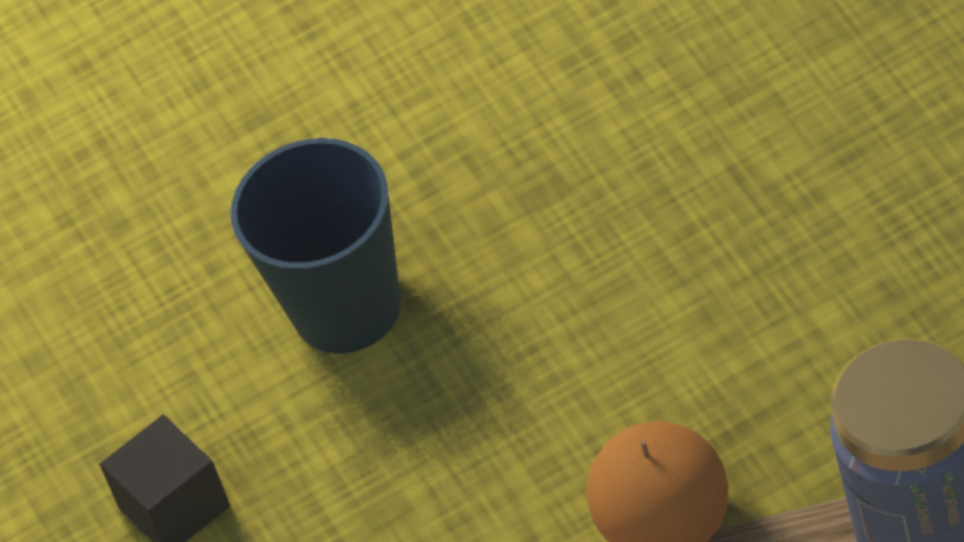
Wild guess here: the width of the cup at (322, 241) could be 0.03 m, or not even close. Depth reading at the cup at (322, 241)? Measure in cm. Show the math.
Actual span ≈ 6.6 cm
Edge pixels: (249, 255), (393, 238)
Span in pixels = √((393 - 249)² + (255 - 238)²) = 145 px
Focal length ≈ 5560 px
Depth = focal length × actual span / span in pixels = 5560 × 6.6 / 145 = 253.1 cm
